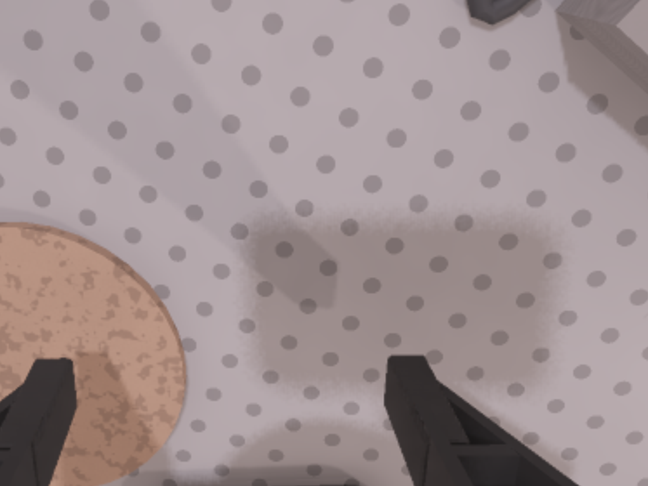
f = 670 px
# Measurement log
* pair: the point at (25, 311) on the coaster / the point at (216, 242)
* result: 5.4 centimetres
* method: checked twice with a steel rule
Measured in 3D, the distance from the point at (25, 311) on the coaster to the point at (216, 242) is 5.4 centimetres.
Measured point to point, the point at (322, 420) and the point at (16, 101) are 11.6 centimetres apart.
